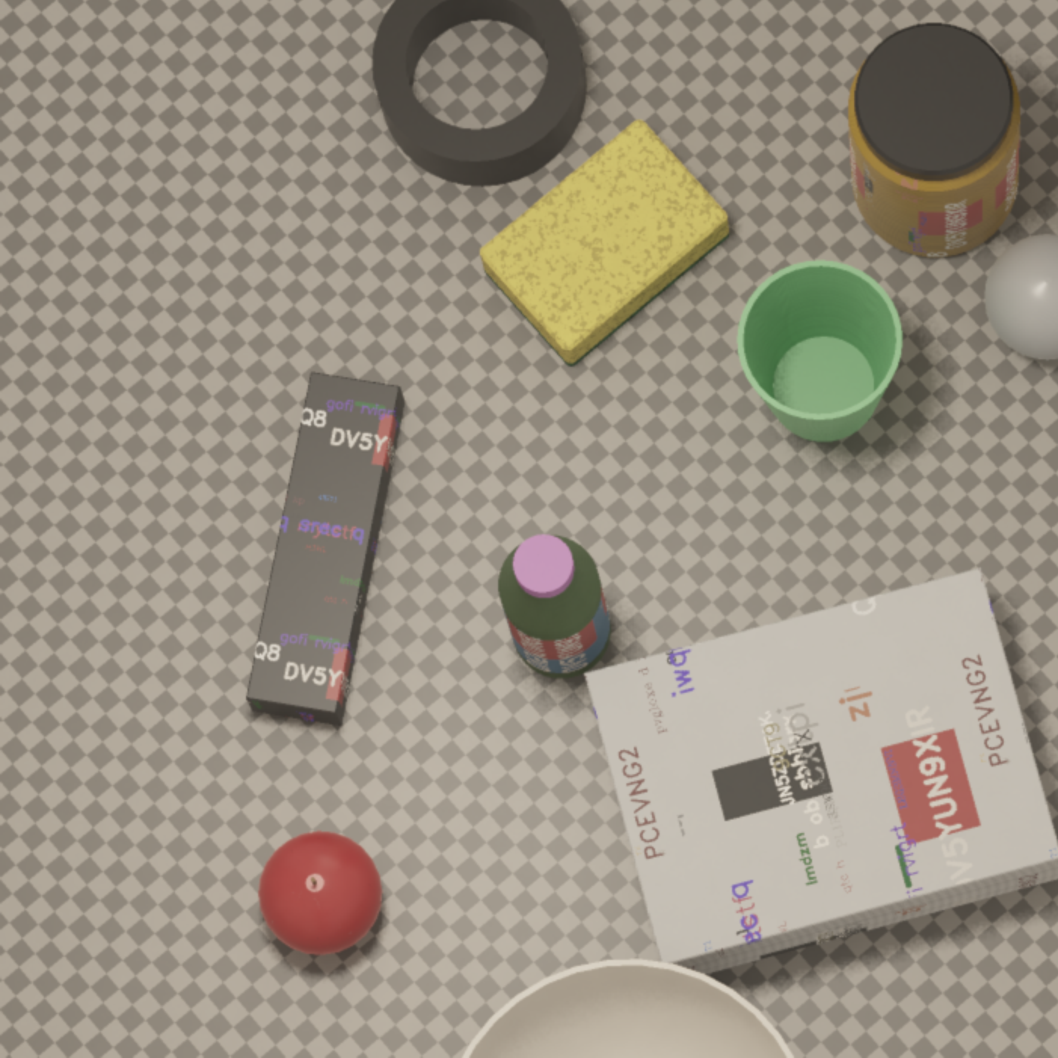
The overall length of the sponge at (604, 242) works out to 0.12 m.
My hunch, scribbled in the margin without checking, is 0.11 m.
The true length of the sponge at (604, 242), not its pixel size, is 0.12 m.
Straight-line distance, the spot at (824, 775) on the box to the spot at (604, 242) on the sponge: 0.32 m.
